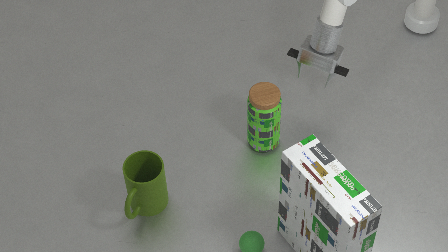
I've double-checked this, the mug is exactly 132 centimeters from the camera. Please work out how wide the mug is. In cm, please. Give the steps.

Depth = 132.0 cm (from the question)
Opposite edges: (126, 186), (166, 180)
Apparent size = sqrt((166 - 126)**2 + (186 - 180)**2) = 40 px
Focal length ~ 780 px
Physical size = depth * apparent size / focal length = 132.0 * 40 / 780 = 6.8 cm
